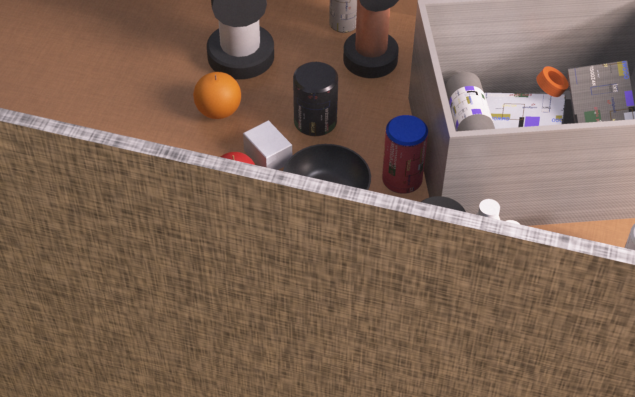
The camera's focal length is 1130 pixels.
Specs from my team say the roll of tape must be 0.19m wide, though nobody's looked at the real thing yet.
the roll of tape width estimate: 0.05m
